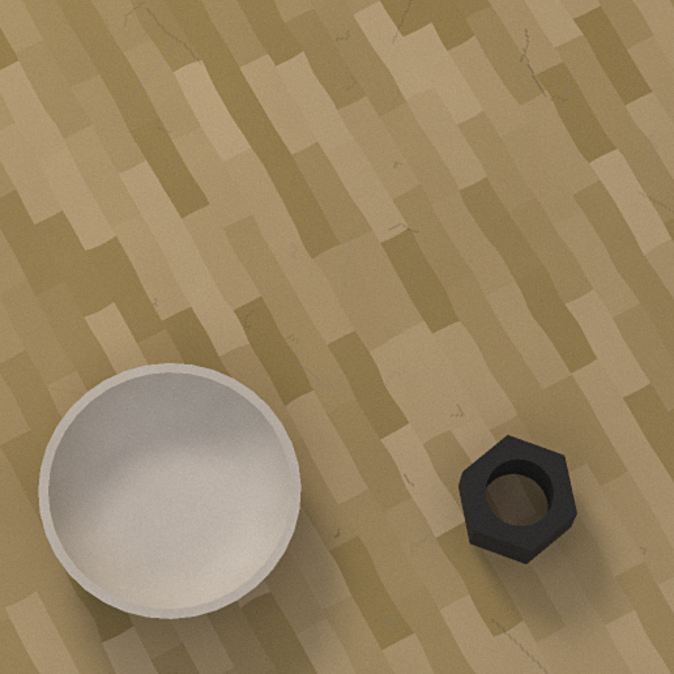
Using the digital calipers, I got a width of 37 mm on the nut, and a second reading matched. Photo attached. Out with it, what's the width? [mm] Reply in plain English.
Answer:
The nut has a width of 37 mm.
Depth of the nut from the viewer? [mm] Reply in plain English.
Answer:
In camera coordinates, the nut has a depth of 901 mm.
